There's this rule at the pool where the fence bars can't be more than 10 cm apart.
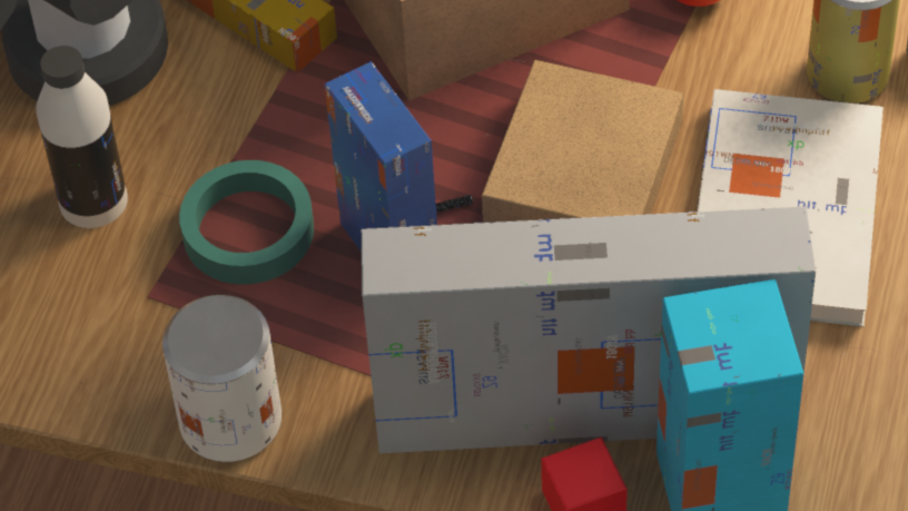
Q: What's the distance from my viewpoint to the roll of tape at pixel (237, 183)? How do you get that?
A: Actual size ≈ 9.8 cm
Endpoints: (182, 230), (312, 214)
Size in the image = sqrt((312 - 182)^2 + (230 - 214)^2) = 131 px
Focal length ≈ 2710 px
Distance from the camera = focal length * actual size / size in the image = 2710 * 9.8 / 131 = 202.7 cm
